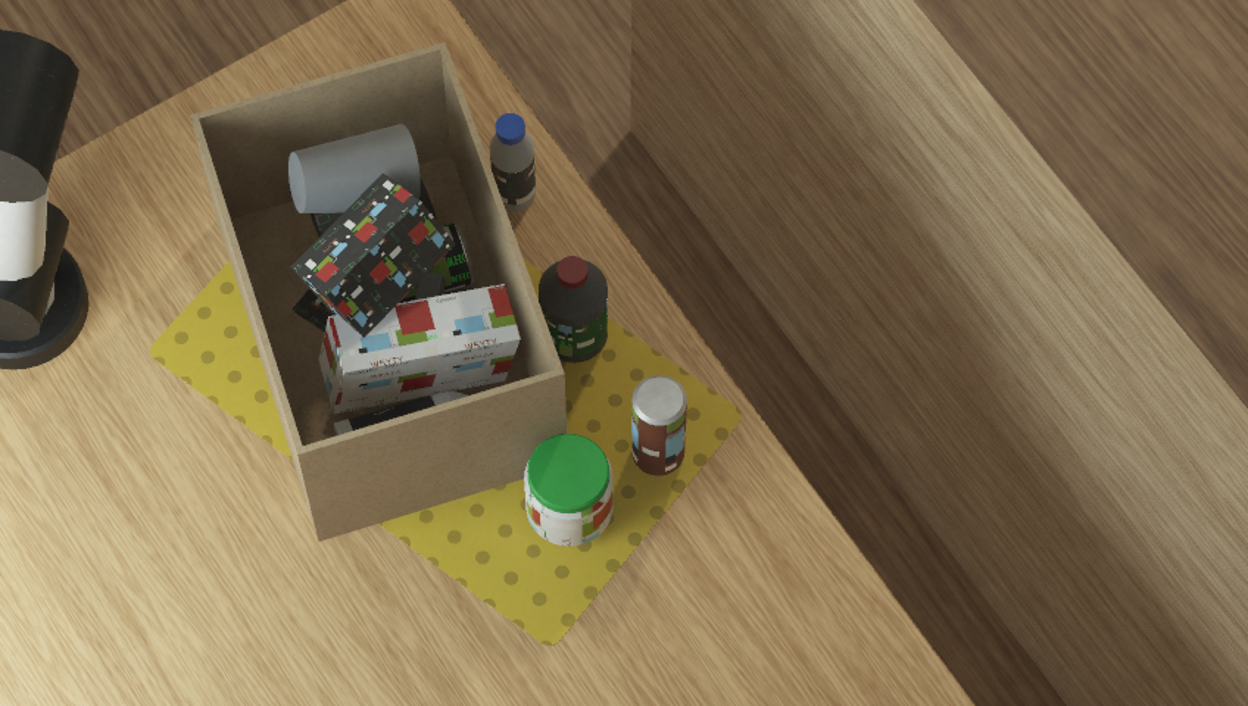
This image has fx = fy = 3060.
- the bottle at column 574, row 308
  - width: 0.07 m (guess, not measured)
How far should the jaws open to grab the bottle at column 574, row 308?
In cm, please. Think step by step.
Depth ≈ 303.2 cm
Edge pixels: (542, 309), (607, 309)
Size in pixels = 607 - 542 = 65 px
True size = depth · size in pixels / focal length = 303.2 · 65 / 3060 = 6.4 cm
